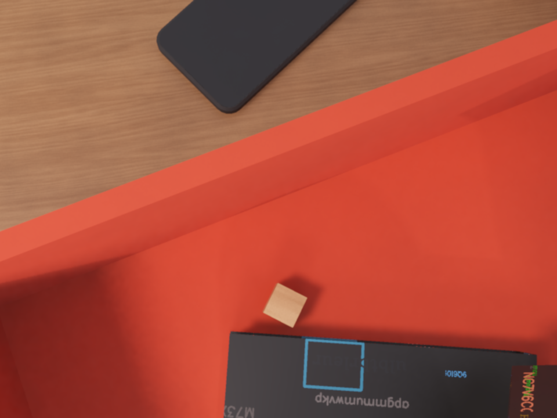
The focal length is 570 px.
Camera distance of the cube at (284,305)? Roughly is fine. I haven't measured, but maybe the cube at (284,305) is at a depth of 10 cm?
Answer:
31 cm
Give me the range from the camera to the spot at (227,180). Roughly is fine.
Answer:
23 cm
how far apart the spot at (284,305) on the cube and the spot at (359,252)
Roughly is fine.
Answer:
6 cm
